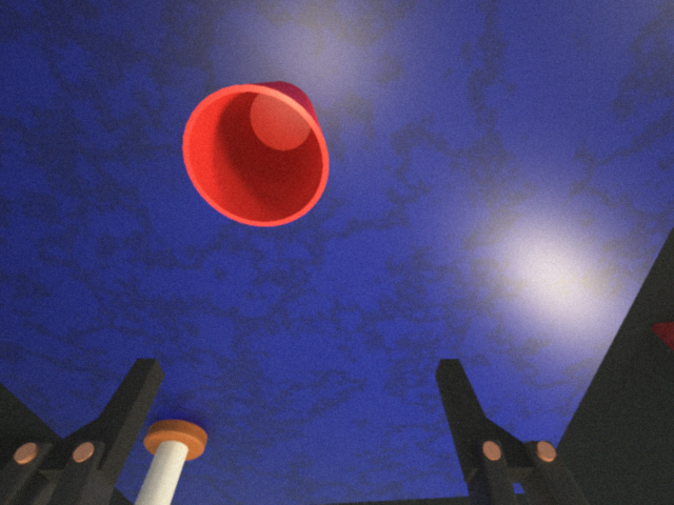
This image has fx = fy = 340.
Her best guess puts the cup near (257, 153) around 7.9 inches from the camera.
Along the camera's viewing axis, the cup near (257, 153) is 10.2 inches out.
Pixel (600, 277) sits 14.3 inches from the camera.
